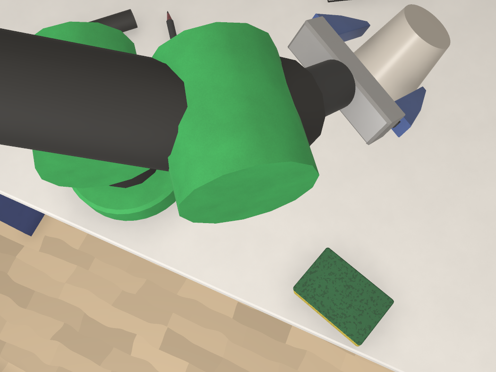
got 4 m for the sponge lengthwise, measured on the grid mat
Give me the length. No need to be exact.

It looks closer to 4 inches, so I'd double-check that 4 m.

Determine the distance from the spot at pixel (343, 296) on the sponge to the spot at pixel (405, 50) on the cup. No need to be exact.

11 inches

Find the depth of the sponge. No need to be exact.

23 inches

